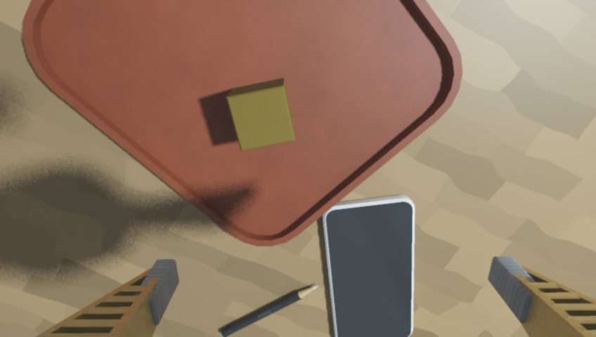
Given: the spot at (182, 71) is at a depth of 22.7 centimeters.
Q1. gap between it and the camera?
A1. 22.7 centimeters.

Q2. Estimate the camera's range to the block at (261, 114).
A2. 20.4 centimeters.

